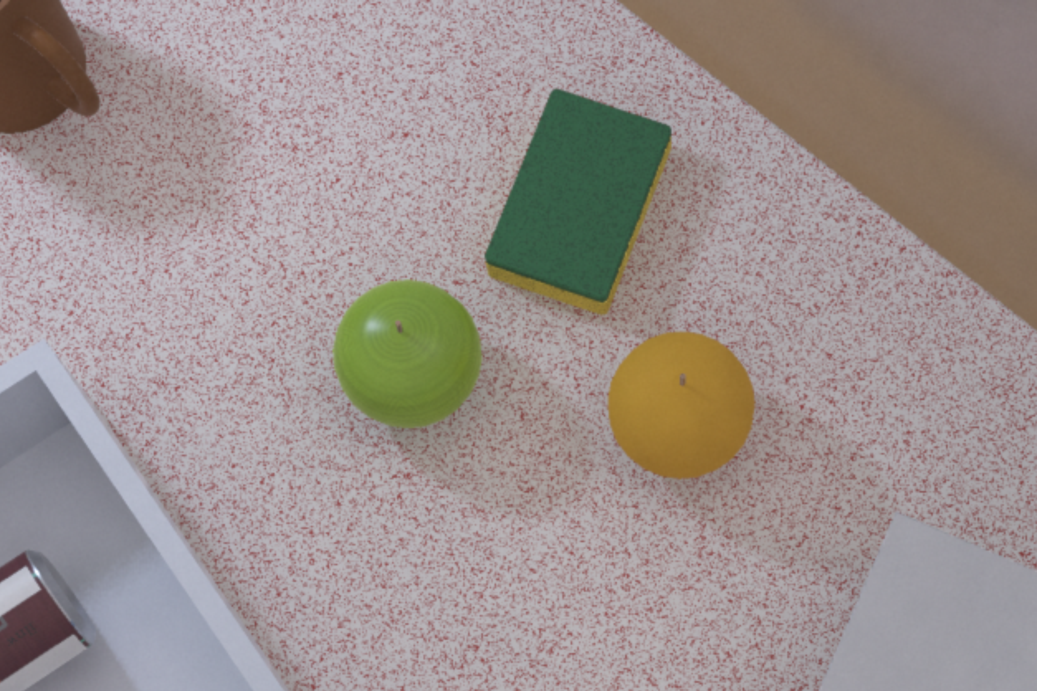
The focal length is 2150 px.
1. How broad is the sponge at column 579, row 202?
approx. 6.6 cm
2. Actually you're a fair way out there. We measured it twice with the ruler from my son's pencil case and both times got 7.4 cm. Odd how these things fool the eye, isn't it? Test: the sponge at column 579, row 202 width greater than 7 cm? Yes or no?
yes
